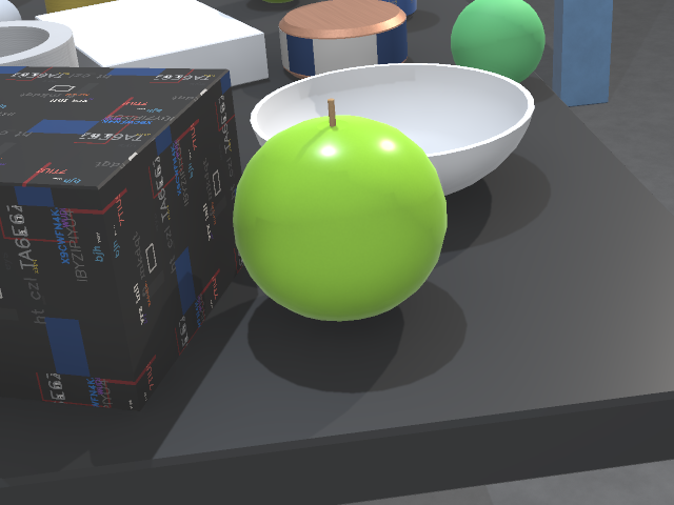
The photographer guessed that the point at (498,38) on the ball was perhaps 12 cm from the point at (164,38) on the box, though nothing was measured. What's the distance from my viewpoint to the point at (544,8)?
~423.7 cm
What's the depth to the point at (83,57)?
~68.2 cm
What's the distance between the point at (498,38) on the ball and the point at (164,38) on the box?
~22.1 cm
